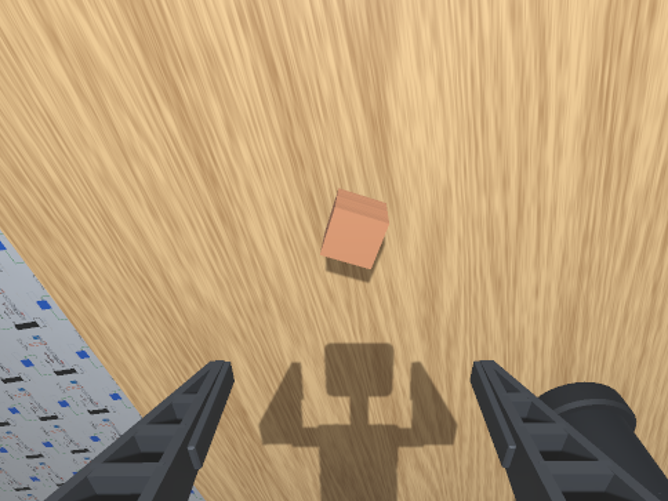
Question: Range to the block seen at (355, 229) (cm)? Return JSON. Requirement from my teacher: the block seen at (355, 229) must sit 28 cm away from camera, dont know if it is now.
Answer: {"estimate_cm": 20.1}

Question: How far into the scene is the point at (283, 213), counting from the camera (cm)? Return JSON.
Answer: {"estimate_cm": 23.6}

